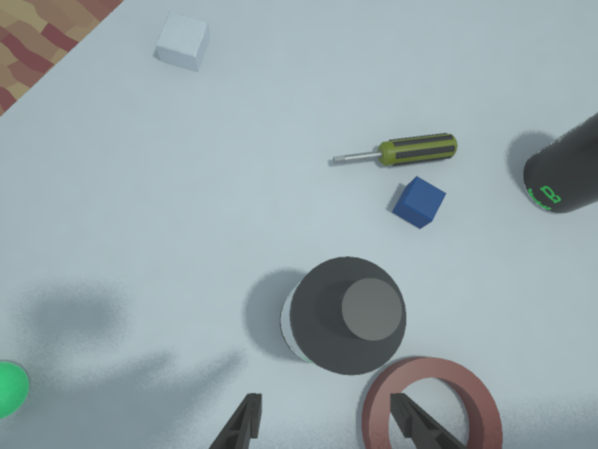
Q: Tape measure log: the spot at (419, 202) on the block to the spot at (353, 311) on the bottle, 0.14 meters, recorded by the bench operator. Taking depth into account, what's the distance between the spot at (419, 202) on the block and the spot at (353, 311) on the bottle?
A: 0.14 meters
